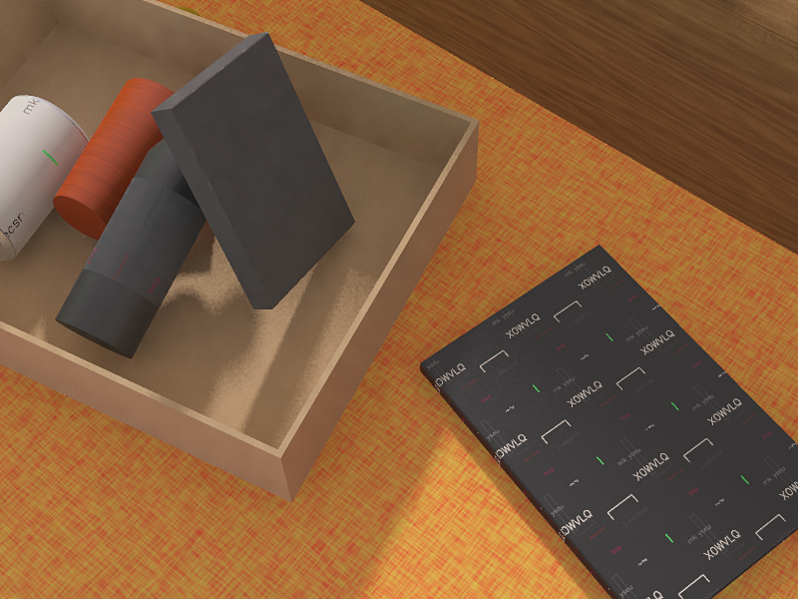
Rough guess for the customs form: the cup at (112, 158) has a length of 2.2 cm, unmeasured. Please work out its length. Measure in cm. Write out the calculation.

Distance ≈ 91.9 cm
Opposite edges: (72, 225), (160, 85)
Span in the image = sqrt((160 - 72)^2 + (225 - 85)^2) = 165 px
Focal length ≈ 1220 px
Real span = distance * span in the image / focal length = 91.9 * 165 / 1220 = 12.4 cm
